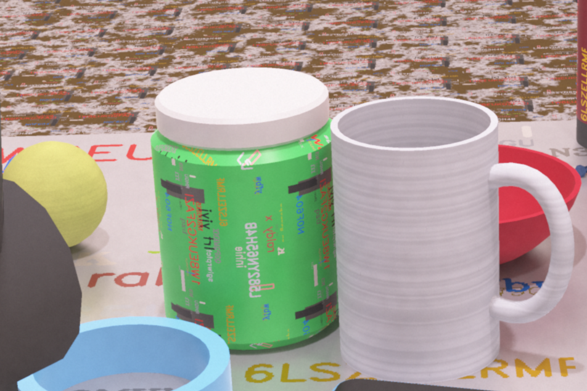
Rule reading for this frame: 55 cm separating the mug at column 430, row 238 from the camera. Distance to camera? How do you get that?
Depth = 55.0 cm (your figure)
There's nothing to calculate: the depth is 55.0 cm.
